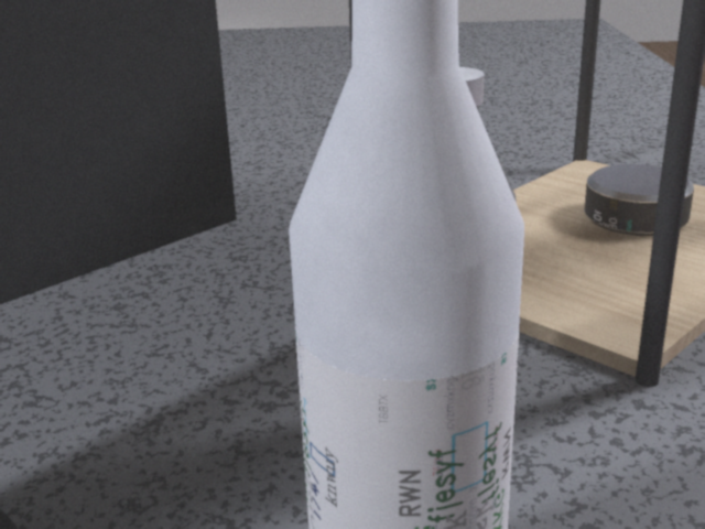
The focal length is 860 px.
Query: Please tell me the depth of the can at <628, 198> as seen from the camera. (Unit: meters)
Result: 0.684
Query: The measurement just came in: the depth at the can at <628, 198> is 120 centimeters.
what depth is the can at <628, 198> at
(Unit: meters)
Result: 1.2
